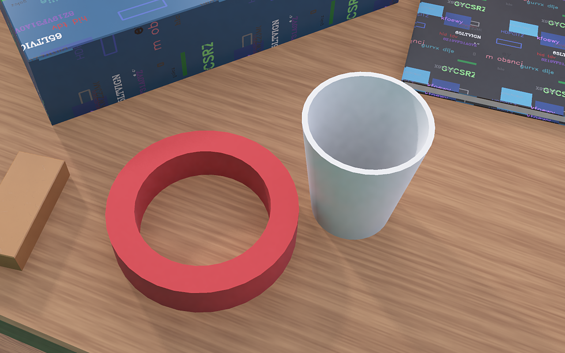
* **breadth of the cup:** 6 centimeters
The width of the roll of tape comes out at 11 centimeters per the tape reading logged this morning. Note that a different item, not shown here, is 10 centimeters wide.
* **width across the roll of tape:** 11 centimeters
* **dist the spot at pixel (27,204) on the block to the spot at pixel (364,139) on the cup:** 20 centimeters
